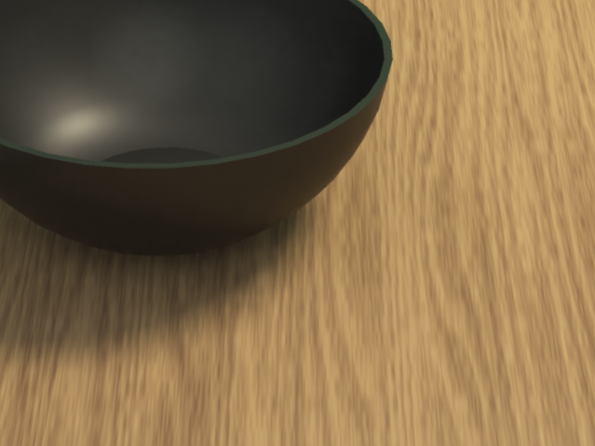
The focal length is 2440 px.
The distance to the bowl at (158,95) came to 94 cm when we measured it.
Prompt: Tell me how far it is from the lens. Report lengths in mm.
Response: 940 millimetres

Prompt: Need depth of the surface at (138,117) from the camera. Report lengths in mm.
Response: 936 millimetres

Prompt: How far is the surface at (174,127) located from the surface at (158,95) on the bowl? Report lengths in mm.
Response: 15 millimetres

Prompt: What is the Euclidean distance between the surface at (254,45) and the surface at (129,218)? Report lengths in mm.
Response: 142 millimetres

